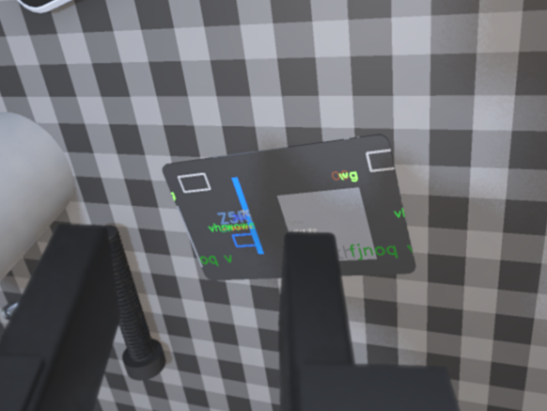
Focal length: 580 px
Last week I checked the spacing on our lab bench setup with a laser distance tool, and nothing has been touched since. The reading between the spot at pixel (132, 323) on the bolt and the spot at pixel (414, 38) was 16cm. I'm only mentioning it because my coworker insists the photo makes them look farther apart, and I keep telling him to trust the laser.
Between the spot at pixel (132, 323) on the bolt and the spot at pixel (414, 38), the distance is 16cm.
